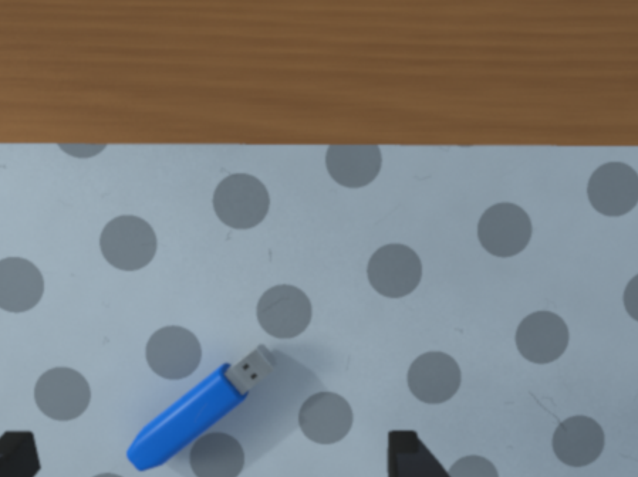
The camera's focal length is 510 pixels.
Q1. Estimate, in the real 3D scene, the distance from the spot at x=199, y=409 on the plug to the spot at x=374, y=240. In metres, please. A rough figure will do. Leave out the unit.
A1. 0.07

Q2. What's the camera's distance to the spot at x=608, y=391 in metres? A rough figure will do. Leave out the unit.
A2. 0.15

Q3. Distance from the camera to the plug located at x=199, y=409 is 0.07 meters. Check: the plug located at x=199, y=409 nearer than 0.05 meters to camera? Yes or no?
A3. No

